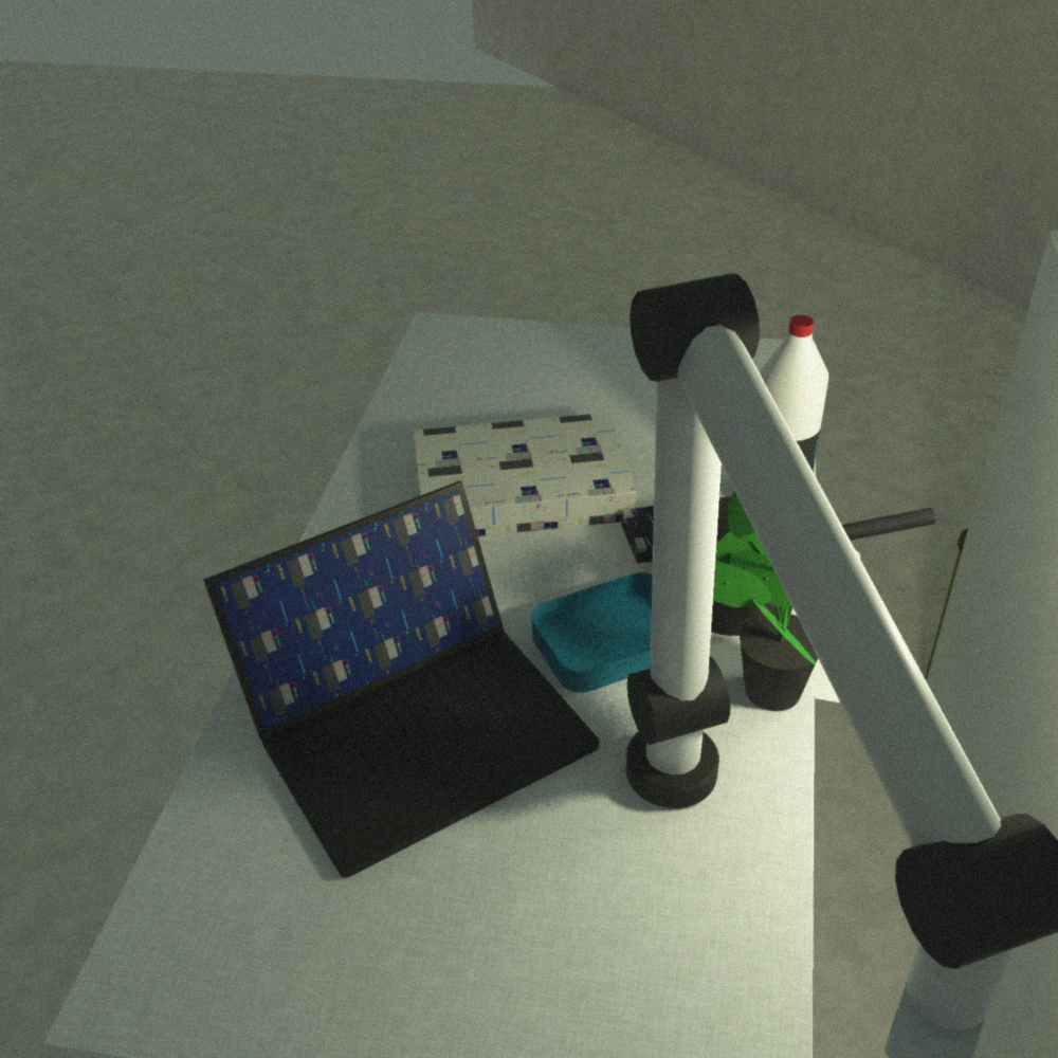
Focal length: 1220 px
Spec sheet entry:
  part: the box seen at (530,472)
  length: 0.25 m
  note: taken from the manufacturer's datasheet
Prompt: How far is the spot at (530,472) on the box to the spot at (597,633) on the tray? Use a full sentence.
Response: The Euclidean distance from the spot at (530,472) on the box to the spot at (597,633) on the tray measures 0.25 m.

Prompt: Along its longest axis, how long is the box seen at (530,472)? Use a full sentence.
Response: The span of the box seen at (530,472) along its longest direction is 0.25 m.

